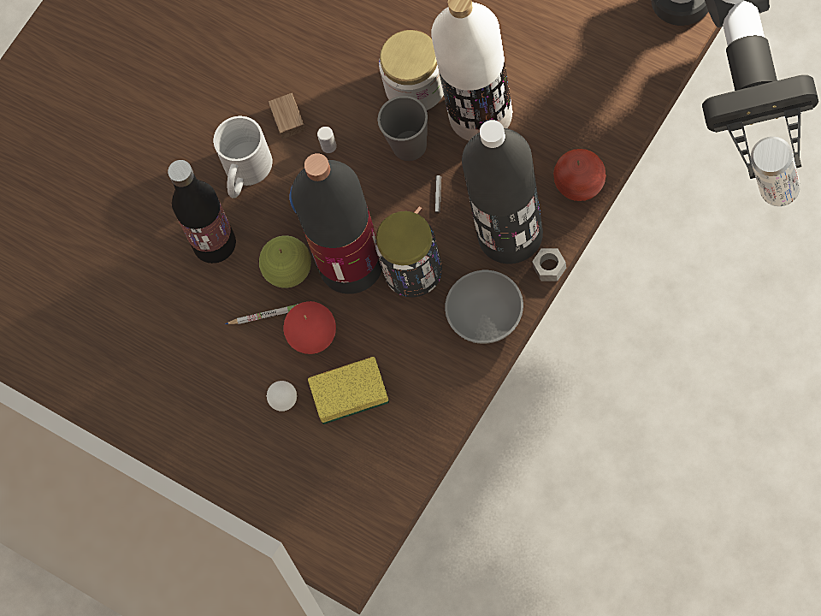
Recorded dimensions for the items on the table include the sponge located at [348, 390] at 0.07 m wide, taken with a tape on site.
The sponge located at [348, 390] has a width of 0.07 m.
